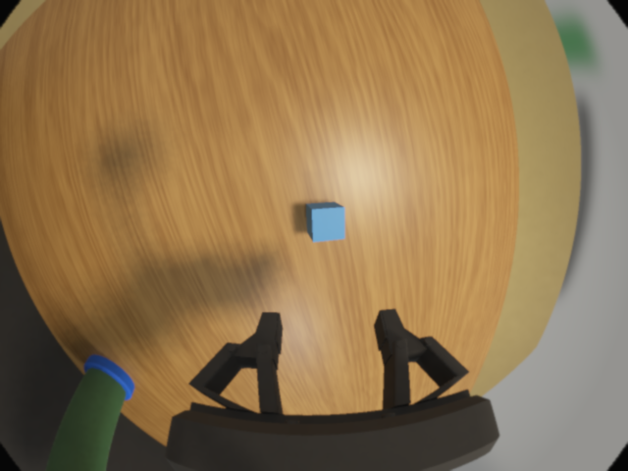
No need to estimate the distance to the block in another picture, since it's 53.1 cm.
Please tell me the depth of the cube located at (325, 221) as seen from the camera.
18.9 cm

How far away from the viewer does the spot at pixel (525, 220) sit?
160.9 cm

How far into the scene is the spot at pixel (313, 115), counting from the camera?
18.7 cm

